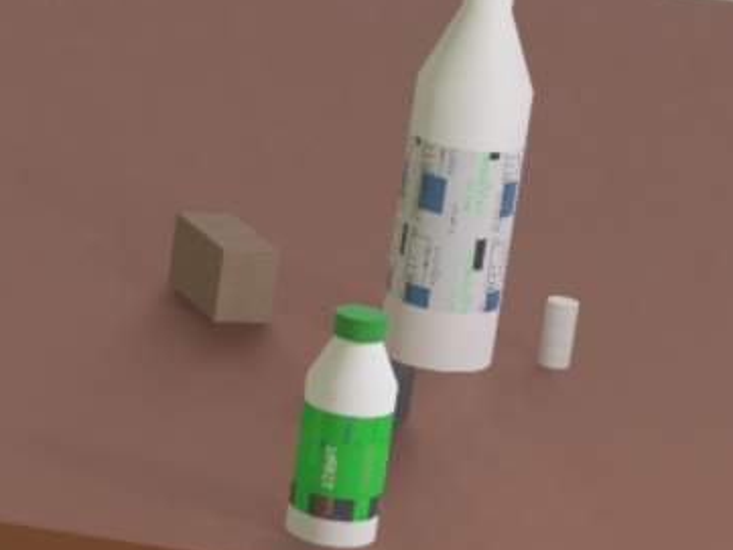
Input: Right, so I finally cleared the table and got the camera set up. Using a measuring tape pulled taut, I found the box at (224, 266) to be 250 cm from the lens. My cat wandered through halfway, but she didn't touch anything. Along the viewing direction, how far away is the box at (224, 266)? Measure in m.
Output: 2.5 m
